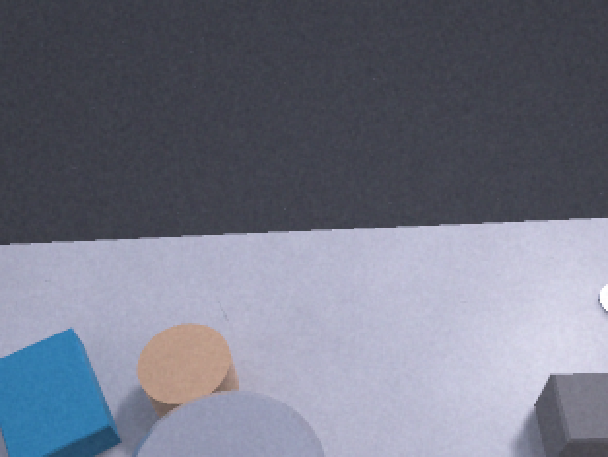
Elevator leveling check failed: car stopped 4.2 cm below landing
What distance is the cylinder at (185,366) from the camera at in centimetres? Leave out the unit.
28.8
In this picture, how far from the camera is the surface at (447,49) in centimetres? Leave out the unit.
212.8
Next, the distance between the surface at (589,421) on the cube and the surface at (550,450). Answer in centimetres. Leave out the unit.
2.6
